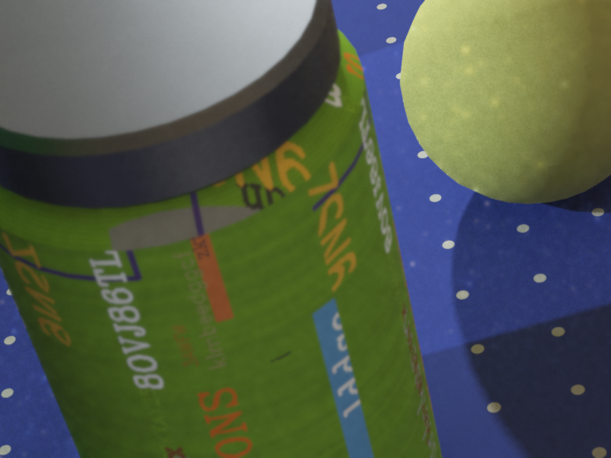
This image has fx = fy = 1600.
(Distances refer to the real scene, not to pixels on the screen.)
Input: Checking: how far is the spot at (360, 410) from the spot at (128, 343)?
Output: Approximately 2 inches.
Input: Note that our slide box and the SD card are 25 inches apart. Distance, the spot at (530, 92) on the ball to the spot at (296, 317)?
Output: Approximately 5 inches.
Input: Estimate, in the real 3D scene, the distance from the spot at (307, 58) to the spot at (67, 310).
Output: Approximately 2.4 inches.
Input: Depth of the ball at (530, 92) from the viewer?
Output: Approximately 15.2 inches.
